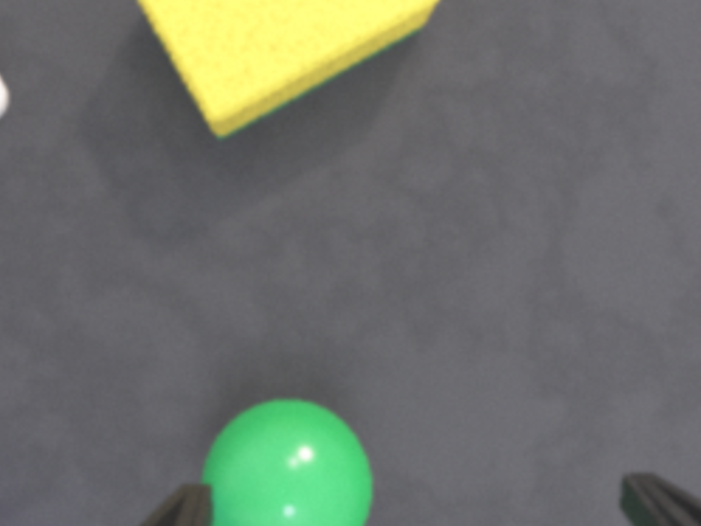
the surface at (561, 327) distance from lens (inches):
11.7
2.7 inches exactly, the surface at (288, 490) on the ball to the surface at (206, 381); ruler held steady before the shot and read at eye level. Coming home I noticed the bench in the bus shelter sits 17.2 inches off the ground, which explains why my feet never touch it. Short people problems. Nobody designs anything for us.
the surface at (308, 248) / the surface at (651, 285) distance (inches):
5.3
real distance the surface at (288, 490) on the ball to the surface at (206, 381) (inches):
2.7
